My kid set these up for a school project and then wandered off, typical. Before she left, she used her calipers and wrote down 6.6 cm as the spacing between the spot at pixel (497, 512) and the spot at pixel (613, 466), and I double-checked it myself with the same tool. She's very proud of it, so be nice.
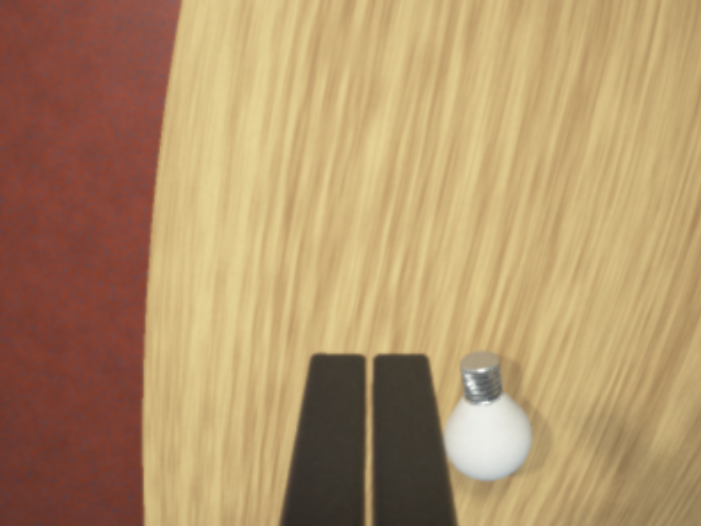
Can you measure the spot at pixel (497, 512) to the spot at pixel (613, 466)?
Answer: 6.6 cm
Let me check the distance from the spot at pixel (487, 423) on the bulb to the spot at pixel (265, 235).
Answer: I get 11.7 cm.
